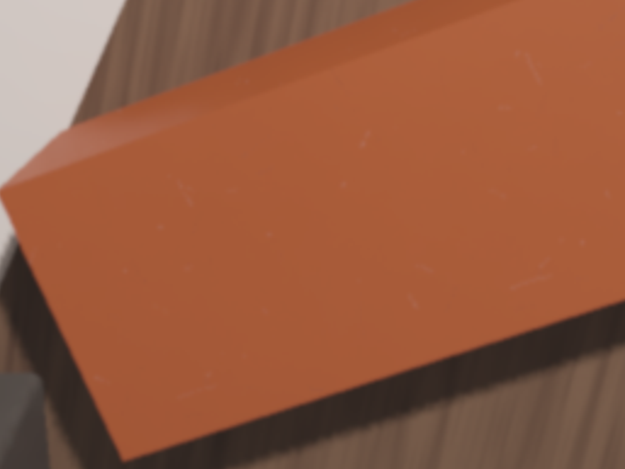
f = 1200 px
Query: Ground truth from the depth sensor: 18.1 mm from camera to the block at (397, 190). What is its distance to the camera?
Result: That 18.1 mm doesn't fit this picture. I'd estimate 18.1 centimeters.
